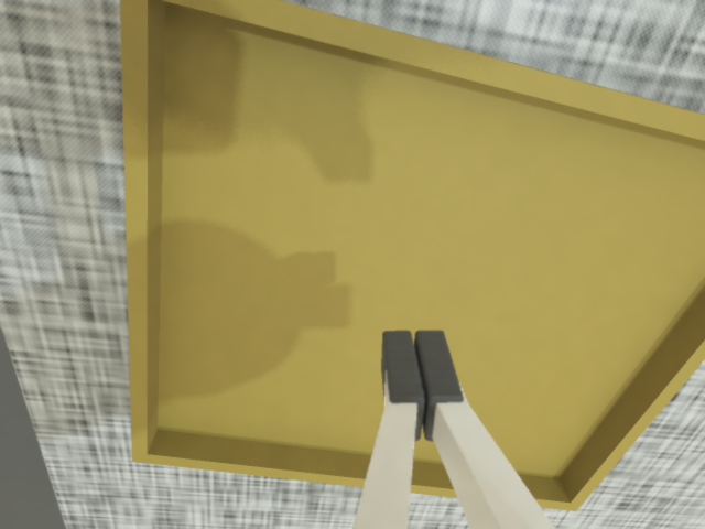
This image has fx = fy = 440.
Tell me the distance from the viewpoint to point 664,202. 16 cm.
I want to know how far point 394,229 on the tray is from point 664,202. 10 cm.
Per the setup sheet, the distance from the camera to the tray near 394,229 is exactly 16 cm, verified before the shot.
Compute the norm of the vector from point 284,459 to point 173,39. 18 cm.
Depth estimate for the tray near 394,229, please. 16 cm.
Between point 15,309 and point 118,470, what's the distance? 11 cm.
